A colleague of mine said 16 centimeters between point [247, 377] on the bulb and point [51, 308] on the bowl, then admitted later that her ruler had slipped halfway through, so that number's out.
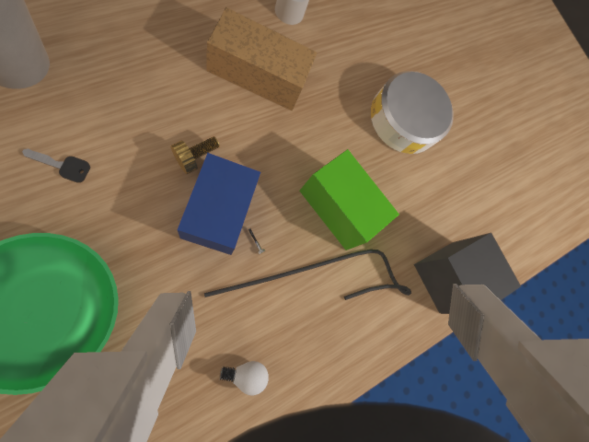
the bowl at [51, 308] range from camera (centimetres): 28.7
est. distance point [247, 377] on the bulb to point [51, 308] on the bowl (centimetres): 16.5
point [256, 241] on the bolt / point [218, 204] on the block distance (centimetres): 5.6
